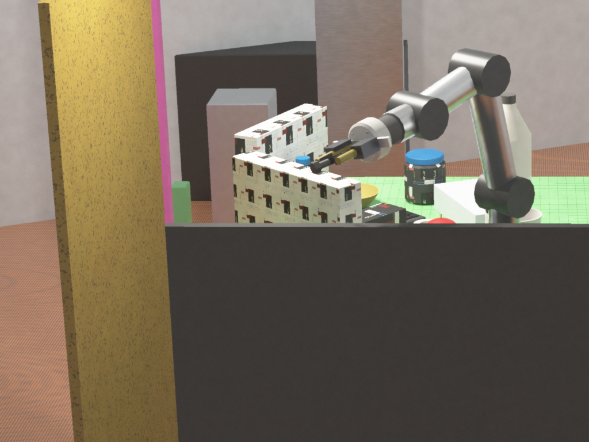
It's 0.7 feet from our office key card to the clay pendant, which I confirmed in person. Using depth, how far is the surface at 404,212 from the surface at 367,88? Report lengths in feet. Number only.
8.6

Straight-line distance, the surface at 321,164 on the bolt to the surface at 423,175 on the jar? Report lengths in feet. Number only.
2.9

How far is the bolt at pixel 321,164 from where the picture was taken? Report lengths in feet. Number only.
9.7

